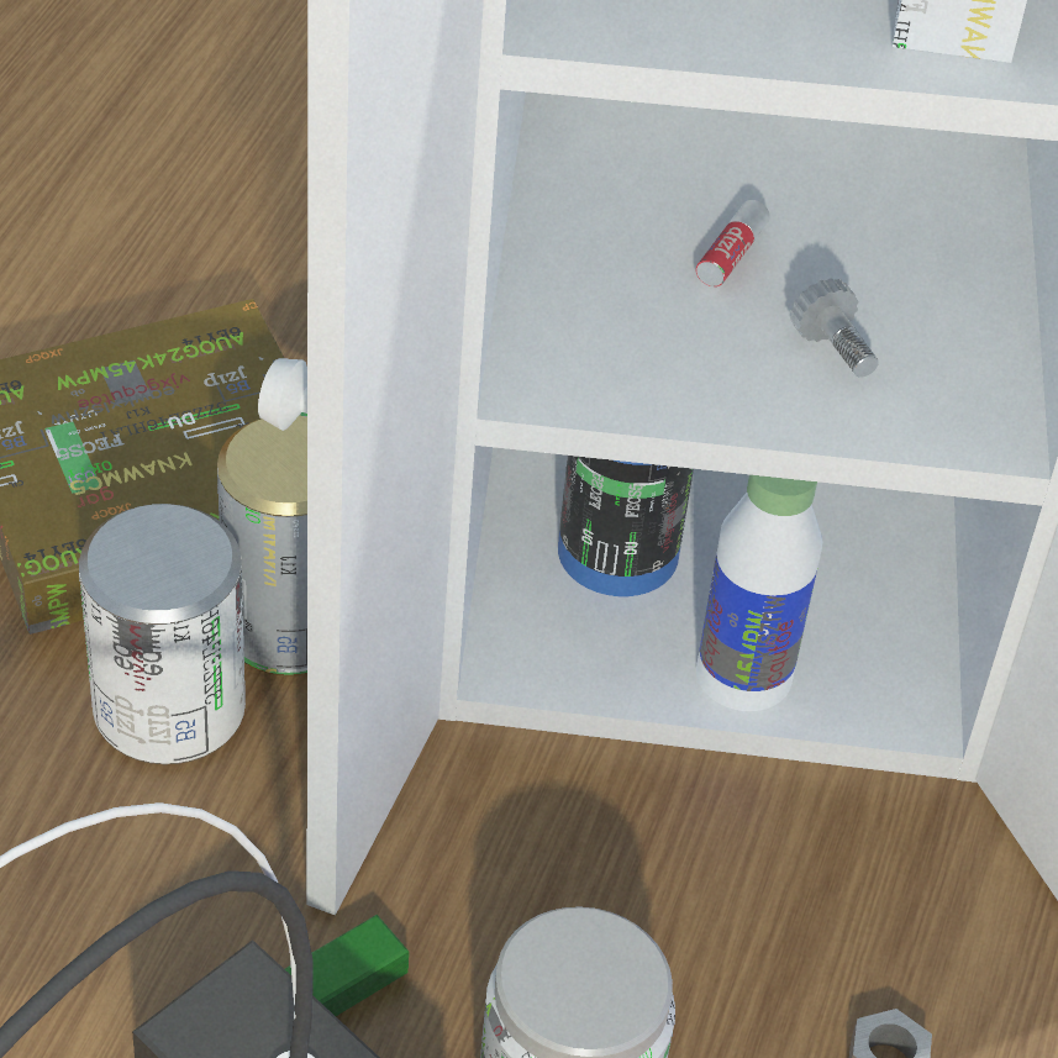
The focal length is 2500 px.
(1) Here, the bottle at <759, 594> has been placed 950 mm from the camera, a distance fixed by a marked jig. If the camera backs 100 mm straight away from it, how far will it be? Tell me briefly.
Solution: Going by the figure you gave, it's 1050 mm.
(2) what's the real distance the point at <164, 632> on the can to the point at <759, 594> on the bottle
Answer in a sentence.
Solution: The point at <164, 632> on the can and the point at <759, 594> on the bottle are 226 mm apart.
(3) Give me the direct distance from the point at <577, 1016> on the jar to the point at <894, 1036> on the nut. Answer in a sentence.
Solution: A straight line from the point at <577, 1016> on the jar to the point at <894, 1036> on the nut would be 148 mm long.
